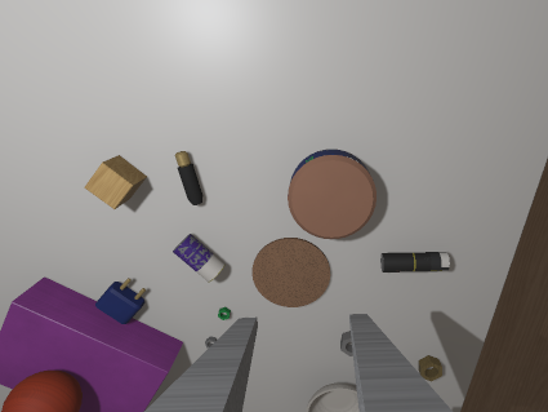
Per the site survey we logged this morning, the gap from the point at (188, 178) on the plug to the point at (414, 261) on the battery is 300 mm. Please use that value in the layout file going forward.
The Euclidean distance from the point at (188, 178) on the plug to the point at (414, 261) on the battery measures 300 mm.
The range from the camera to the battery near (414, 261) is 458 mm.
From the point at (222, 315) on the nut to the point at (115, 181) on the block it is 233 mm.
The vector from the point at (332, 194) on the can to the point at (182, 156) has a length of 182 mm.
